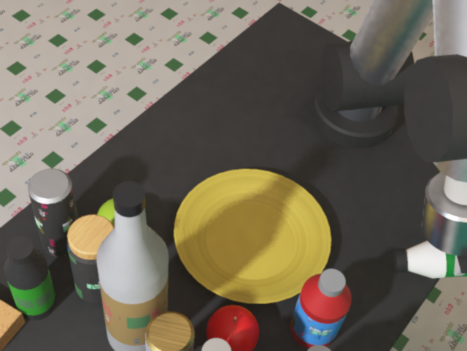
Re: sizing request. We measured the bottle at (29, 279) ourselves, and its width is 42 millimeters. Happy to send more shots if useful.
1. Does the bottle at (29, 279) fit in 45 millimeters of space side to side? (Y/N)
Y
